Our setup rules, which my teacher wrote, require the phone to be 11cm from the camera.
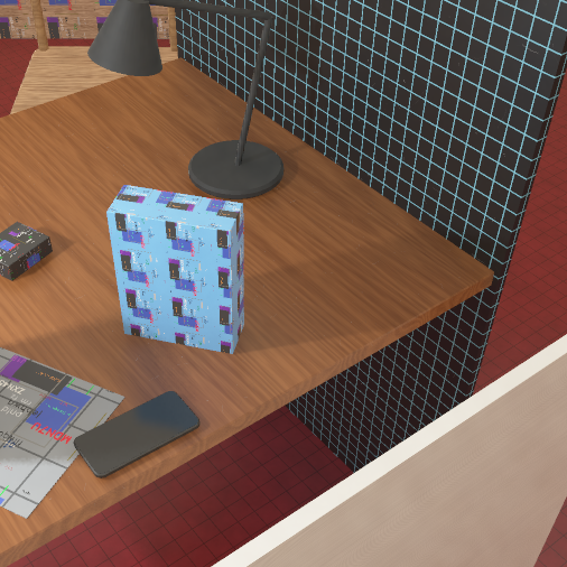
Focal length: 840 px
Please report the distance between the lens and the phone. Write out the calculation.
Actual span ≈ 14.7 cm
Edge pixels: (84, 460), (188, 408)
Span in the image = sqrt((188 - 84)^2 + (460 - 408)^2) = 116 px
Distance = focal length * actual span / span in the image = 840 * 14.7 / 116 = 106.4 cm
